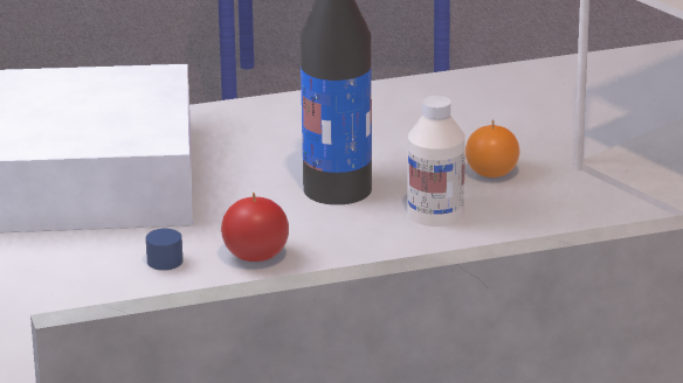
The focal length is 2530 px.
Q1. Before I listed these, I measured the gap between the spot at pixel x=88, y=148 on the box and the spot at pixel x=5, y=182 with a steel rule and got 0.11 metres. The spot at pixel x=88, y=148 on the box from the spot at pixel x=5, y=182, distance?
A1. 0.11 metres

